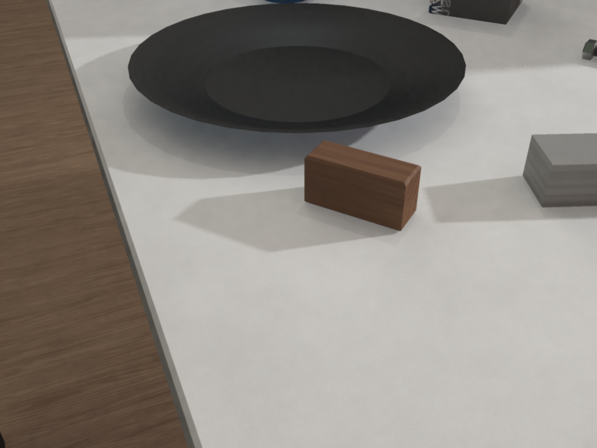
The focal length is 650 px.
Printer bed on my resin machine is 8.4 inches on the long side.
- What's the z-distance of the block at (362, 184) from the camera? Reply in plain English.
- The block at (362, 184) has a depth from the camera of 11.5 inches.
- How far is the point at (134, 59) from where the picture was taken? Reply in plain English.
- In camera coordinates, the point at (134, 59) has a depth of 16.1 inches.
